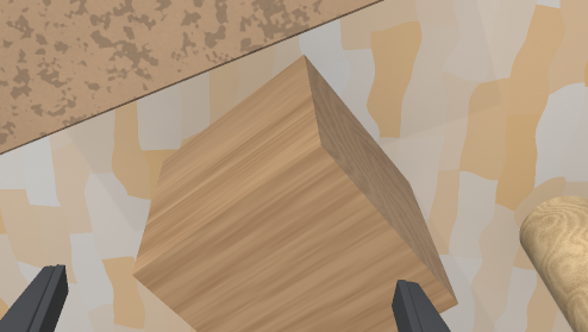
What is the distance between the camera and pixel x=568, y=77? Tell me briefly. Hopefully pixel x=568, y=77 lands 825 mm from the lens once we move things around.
Close to 195 mm.
